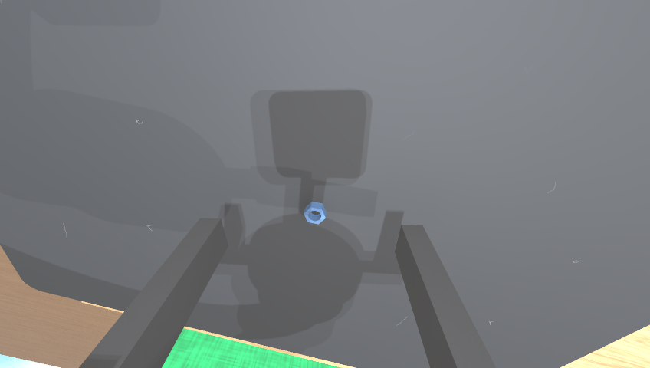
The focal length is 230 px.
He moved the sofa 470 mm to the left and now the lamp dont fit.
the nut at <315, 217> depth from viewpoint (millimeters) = 154
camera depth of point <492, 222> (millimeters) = 149
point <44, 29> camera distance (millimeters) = 111
